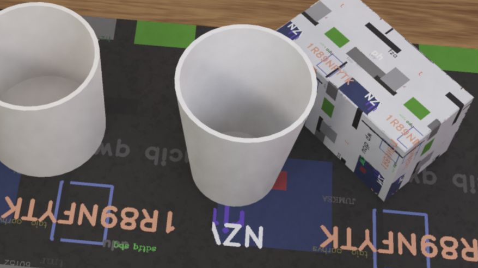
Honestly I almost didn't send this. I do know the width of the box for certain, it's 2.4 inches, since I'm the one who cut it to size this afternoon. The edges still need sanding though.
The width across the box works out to 2.4 inches.
